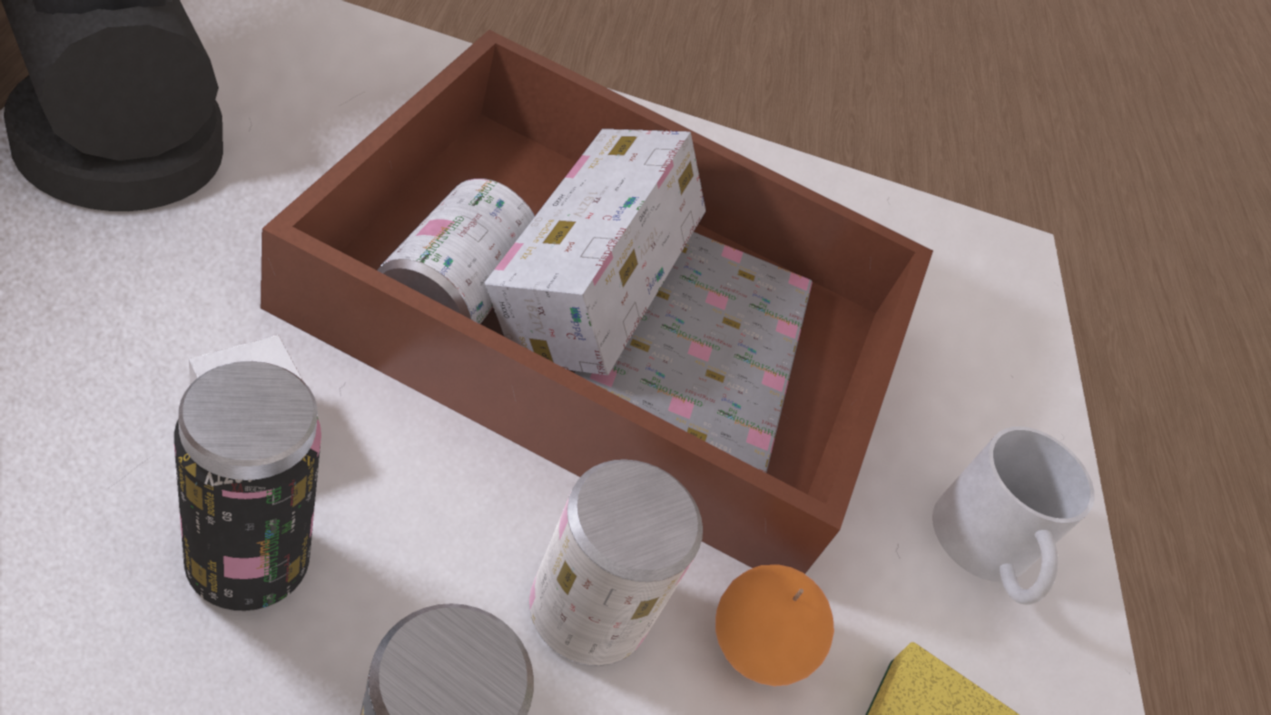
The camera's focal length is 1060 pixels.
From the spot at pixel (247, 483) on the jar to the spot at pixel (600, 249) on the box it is 29.1 cm.
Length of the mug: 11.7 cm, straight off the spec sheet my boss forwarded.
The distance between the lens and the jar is 52.6 cm.
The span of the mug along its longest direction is 11.7 cm.
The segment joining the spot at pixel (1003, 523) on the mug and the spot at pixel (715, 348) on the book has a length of 24.9 cm.
